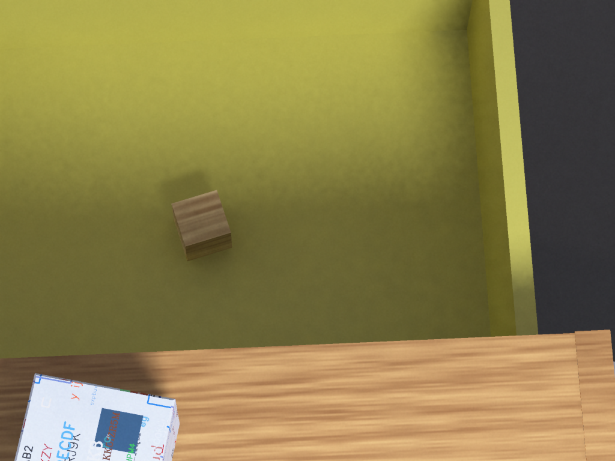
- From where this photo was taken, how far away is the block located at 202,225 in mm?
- approximately 912mm
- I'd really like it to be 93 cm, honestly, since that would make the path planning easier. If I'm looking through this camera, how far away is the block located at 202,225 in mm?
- approximately 912mm
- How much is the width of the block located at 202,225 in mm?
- approximately 20mm
